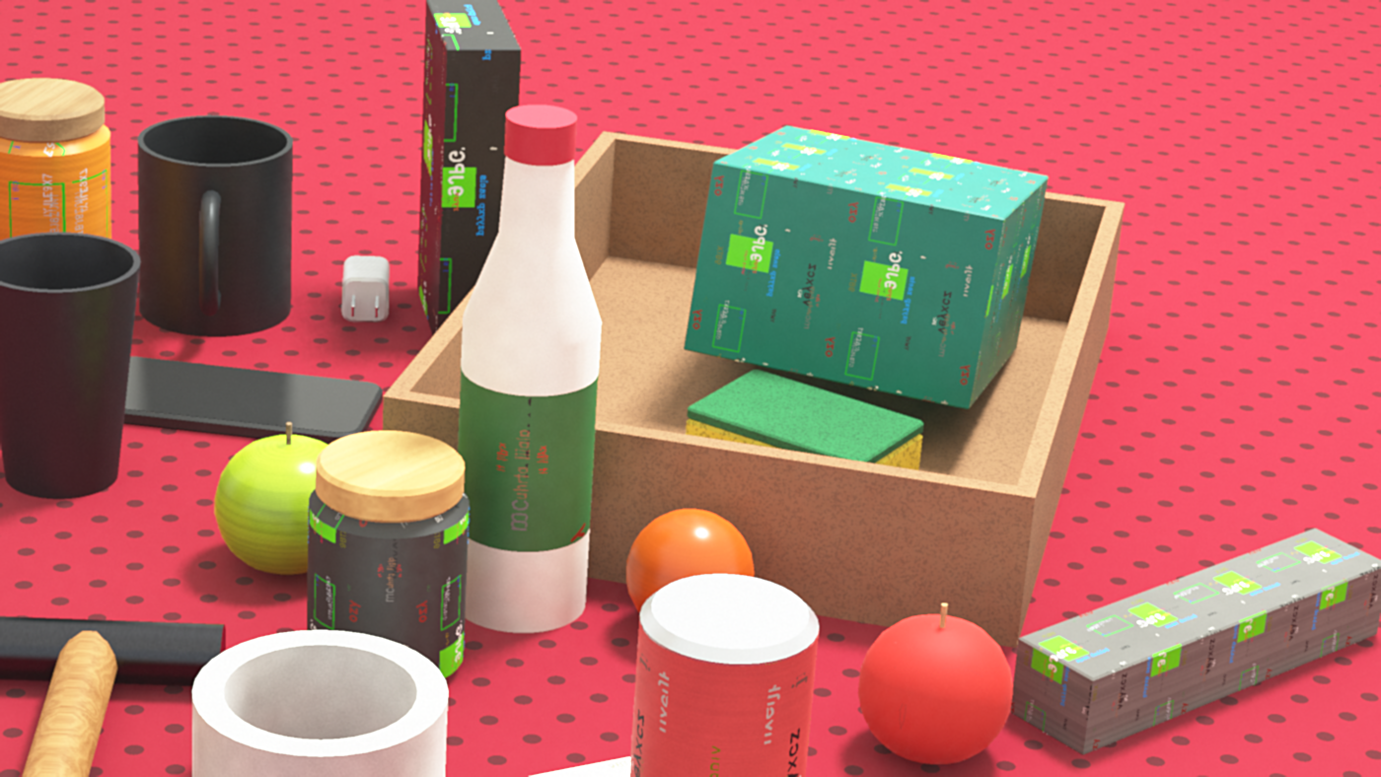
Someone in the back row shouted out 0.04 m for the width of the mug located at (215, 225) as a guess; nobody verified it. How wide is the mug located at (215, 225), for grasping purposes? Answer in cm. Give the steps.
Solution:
Depth ≈ 163.0 cm
Edge pixels: (138, 226), (291, 226)
Size in the image = 291 − 138 = 153 px
Focal length ≈ 3050 px
Actual size = depth × size in the image / focal length = 163.0 × 153 / 3050 = 8.2 cm
